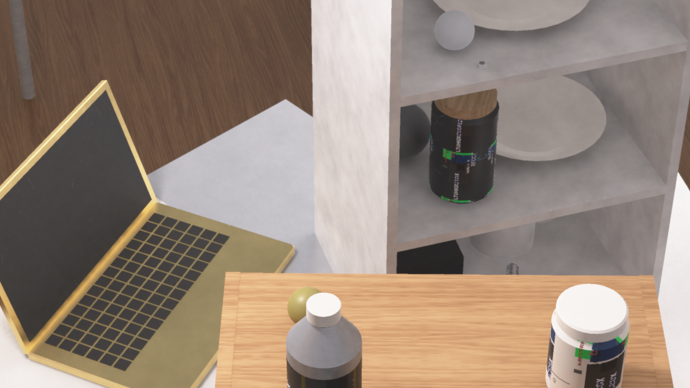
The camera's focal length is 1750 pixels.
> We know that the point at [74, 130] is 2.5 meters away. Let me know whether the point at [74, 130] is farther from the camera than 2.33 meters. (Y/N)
Y
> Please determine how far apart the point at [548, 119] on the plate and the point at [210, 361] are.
~0.57 meters
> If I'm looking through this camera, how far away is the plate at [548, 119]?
~2.44 meters
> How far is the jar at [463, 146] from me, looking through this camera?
~2.24 meters
